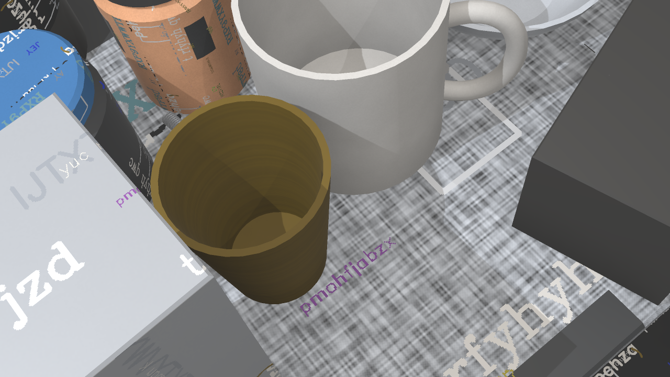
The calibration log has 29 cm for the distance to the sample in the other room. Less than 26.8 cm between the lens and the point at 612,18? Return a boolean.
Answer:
false
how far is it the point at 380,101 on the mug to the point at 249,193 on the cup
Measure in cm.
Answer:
8.7
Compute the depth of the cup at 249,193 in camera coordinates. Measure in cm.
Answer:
36.1
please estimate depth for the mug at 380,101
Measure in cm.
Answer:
31.1
